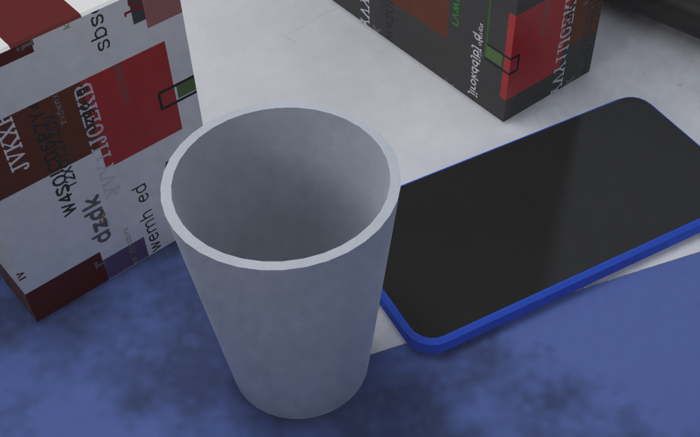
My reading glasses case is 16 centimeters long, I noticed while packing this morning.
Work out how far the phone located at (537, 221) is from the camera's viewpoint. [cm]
36.6 centimeters

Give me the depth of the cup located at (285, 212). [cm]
31.8 centimeters

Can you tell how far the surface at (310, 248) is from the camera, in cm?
32.8 centimeters

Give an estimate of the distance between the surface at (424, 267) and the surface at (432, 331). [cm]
2.9 centimeters

